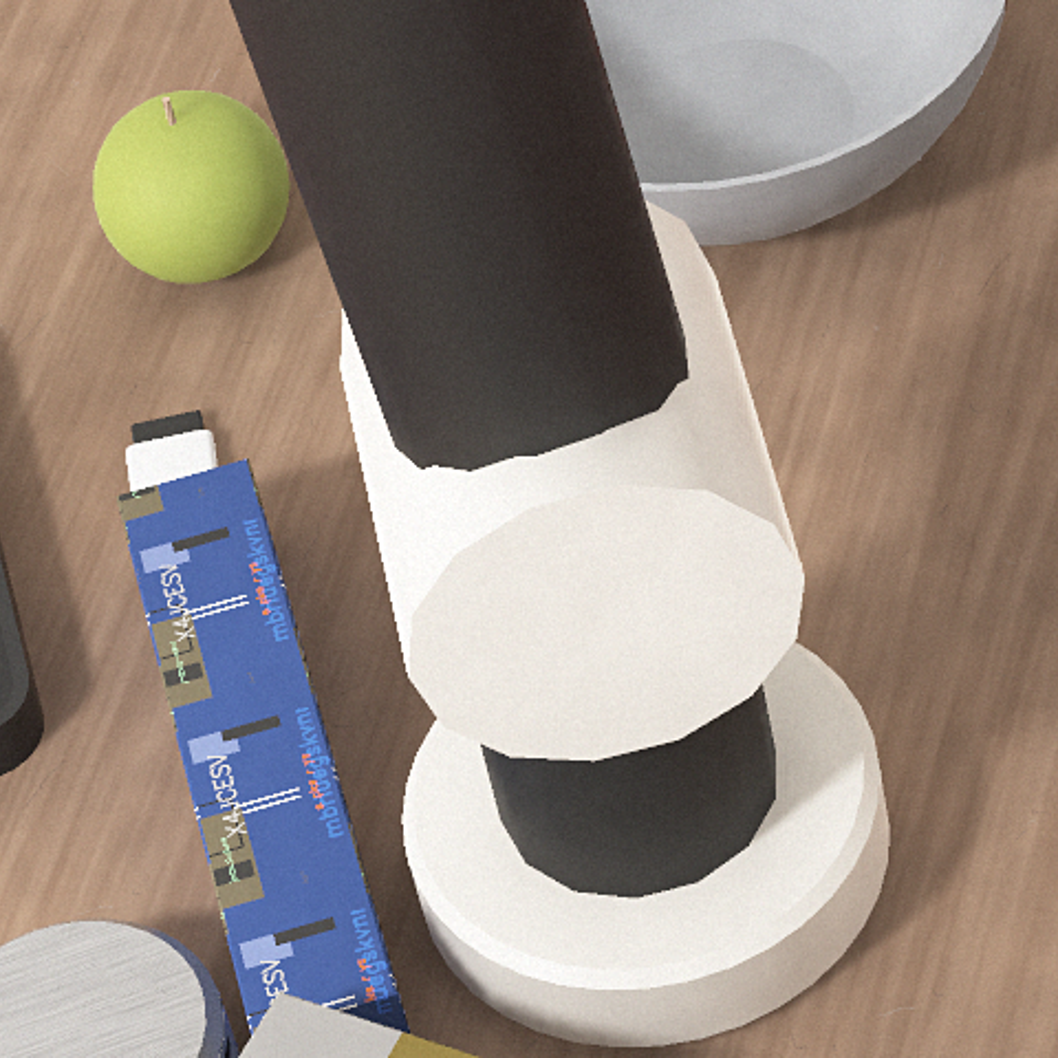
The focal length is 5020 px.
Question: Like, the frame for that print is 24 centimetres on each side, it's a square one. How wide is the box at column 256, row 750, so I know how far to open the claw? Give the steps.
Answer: Distance from the camera ≈ 142.7 cm
Edge pixels: (188, 784), (328, 745)
Apparent size = √((328 − 188)² + (784 − 745)²) = 145 px
Actual size = distance from the camera × apparent size / focal length = 142.7 × 145 / 5020 = 4.1 cm
